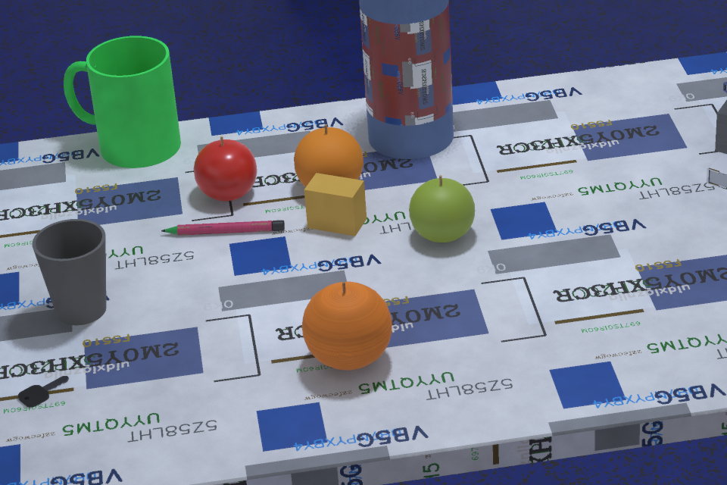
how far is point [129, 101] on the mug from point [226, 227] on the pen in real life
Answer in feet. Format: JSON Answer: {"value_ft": 0.6}
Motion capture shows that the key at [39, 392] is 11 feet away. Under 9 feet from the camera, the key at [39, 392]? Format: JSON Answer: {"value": false}
